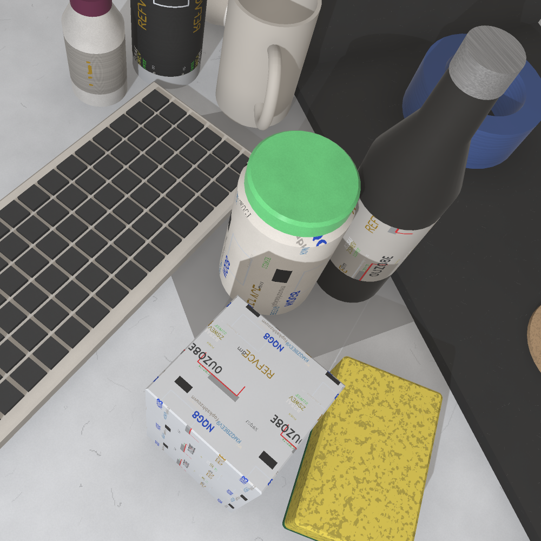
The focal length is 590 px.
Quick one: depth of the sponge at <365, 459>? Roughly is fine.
0.37 meters
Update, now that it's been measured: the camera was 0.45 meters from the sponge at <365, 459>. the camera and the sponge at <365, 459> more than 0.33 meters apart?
yes
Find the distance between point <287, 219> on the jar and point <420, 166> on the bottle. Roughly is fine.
0.1 meters
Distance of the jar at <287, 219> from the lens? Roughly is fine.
0.4 meters
